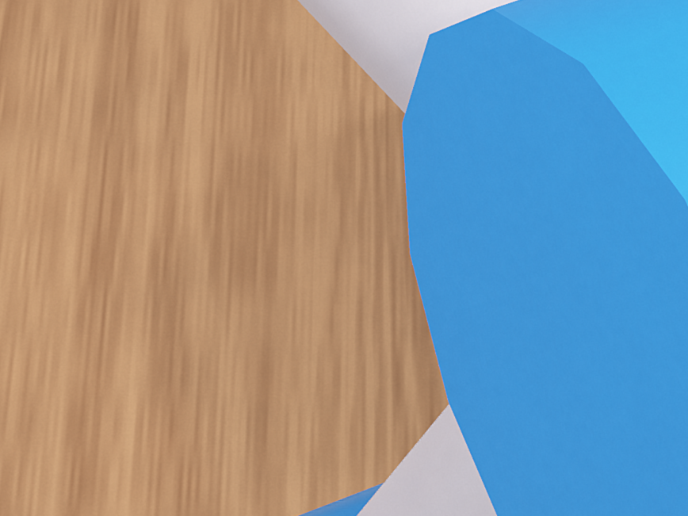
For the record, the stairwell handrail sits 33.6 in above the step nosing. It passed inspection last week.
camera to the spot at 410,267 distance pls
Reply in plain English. The distance between the lens and the spot at 410,267 is 27.5 in.
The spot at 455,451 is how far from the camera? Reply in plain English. The spot at 455,451 is at a depth of 12.5 in.
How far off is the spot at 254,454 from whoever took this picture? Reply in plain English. The spot at 254,454 has a depth from the camera of 26 in.
